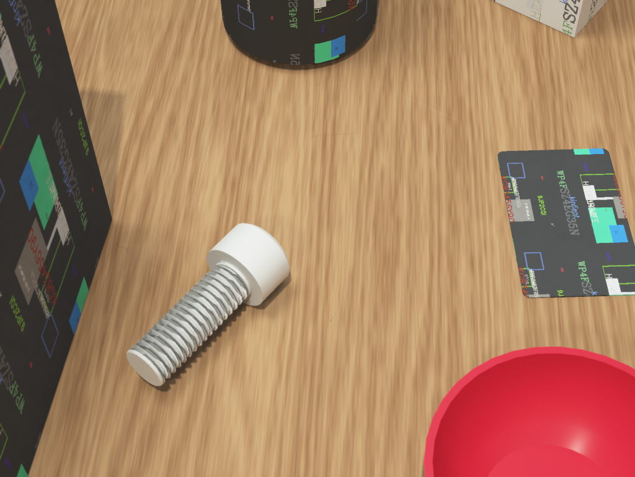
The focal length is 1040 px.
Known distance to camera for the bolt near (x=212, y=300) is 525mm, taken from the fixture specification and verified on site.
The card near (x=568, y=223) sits 588mm from the camera.
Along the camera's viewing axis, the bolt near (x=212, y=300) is 525mm out.
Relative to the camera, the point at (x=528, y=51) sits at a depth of 678mm.
